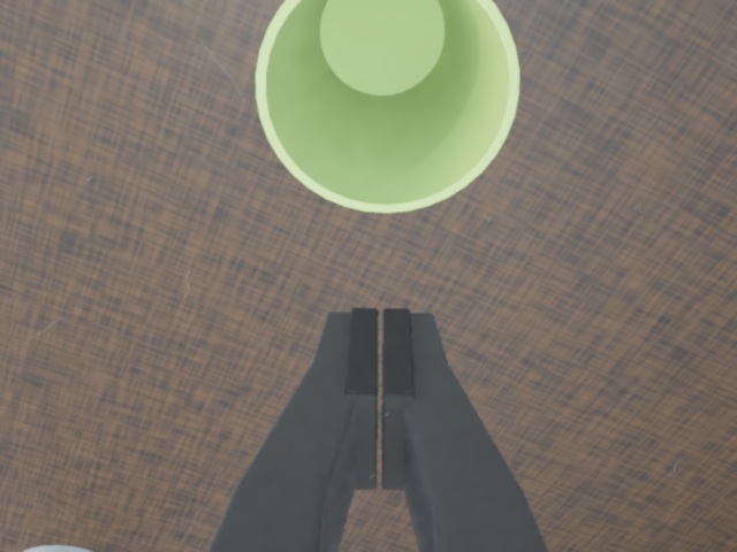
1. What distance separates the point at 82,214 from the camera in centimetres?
About 33.3cm
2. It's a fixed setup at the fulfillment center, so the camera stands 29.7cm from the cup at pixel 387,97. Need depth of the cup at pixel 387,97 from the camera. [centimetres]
29.7cm
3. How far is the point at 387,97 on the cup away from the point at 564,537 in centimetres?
About 31.6cm
